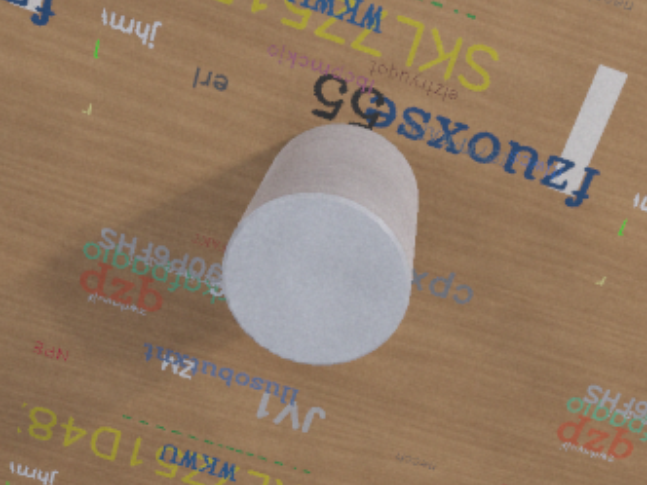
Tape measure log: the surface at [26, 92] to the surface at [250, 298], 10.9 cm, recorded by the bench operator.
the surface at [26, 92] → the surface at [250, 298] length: 10.9 cm
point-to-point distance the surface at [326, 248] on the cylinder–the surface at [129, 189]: 9.7 cm
